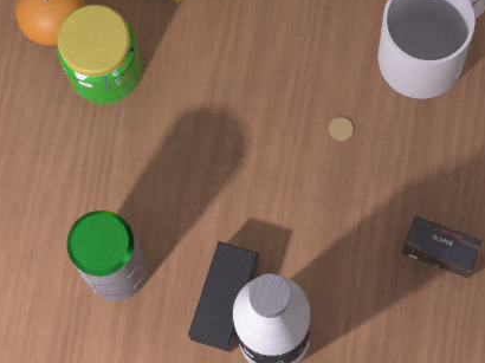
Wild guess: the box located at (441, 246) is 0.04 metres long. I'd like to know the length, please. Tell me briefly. It measures roughly 0.06 metres.
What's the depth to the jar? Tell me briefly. That's 1.53 metres.
